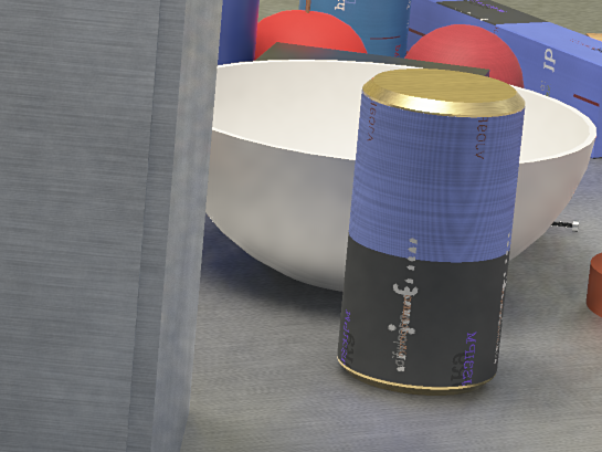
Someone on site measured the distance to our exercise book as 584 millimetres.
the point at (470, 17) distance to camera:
1820 millimetres
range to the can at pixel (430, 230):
1297 millimetres
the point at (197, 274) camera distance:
1234 millimetres
